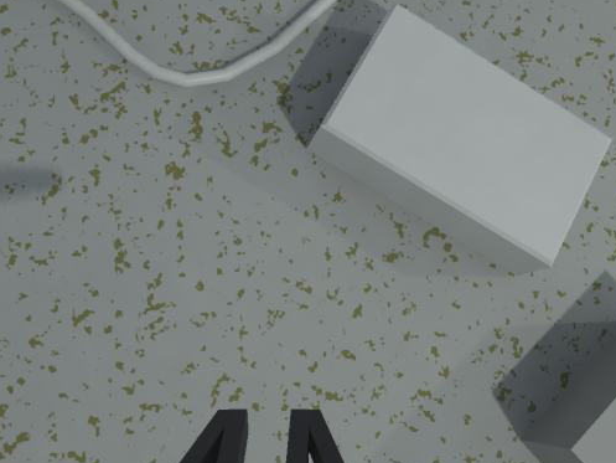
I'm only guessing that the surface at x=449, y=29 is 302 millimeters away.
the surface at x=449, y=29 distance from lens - 259 millimeters.
